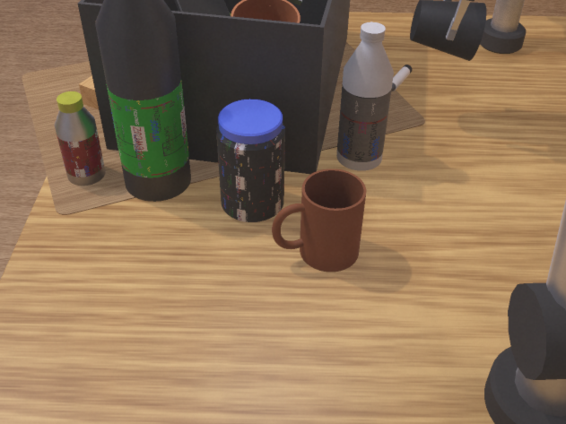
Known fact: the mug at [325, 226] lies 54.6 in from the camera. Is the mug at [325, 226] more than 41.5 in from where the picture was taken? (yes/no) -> yes
